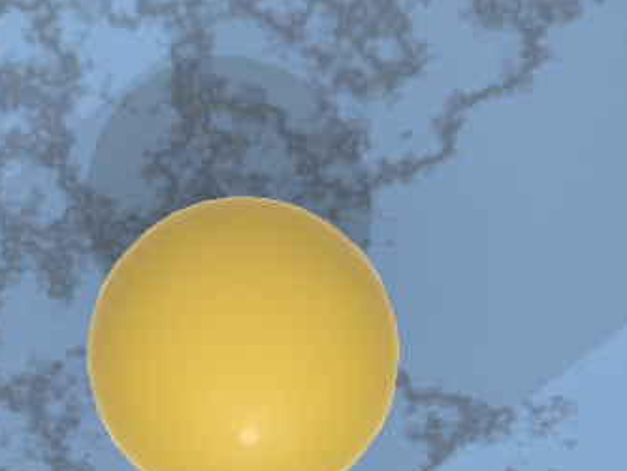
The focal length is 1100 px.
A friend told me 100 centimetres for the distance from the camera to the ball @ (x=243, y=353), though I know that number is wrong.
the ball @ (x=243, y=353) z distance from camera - 17.4 centimetres.
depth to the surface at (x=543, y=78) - 21.7 centimetres.
